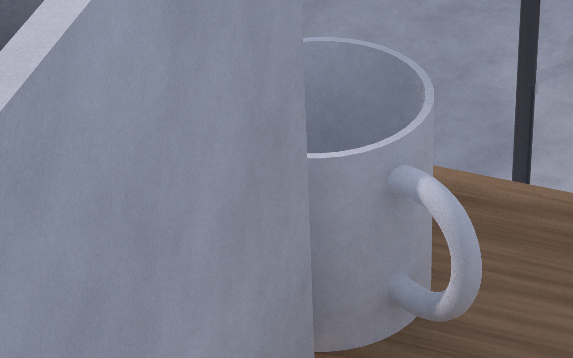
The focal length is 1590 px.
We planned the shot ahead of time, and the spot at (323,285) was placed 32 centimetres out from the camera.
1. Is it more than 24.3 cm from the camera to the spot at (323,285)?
Yes.
